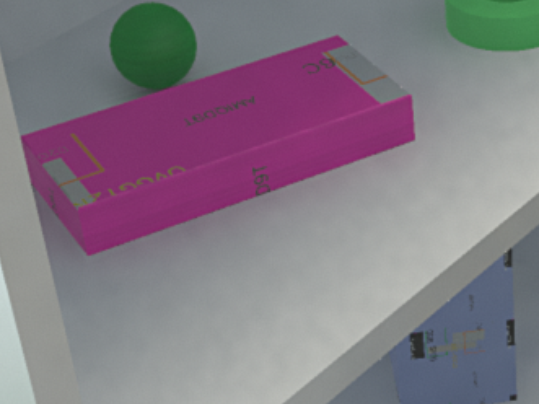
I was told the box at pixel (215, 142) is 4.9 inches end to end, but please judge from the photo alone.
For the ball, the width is 1.6 inches.
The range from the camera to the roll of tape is 34.4 inches.
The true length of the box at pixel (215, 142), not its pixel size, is 6.6 inches.
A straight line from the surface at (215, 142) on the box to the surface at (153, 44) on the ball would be 3.6 inches long.
